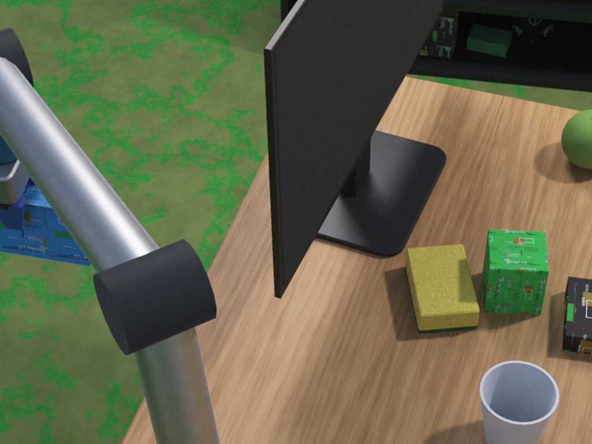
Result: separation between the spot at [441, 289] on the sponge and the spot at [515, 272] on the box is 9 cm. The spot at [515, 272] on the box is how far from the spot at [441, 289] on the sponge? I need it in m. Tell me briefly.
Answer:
It comes to 0.09 m.
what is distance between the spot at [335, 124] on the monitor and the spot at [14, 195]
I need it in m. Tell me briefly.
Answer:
Straight line: 0.37 m.
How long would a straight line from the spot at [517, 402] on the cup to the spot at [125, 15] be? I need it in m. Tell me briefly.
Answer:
1.76 m
